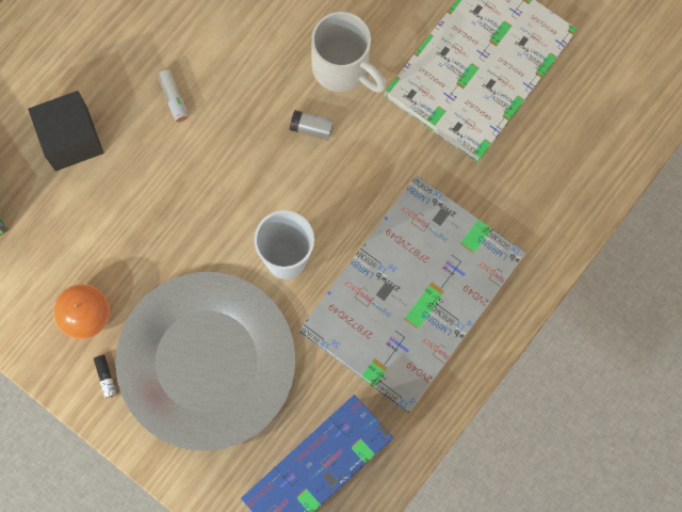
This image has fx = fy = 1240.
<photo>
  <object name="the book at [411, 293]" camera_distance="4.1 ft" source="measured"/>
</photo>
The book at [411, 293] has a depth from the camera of 4.1 ft.
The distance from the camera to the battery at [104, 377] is 4 ft.
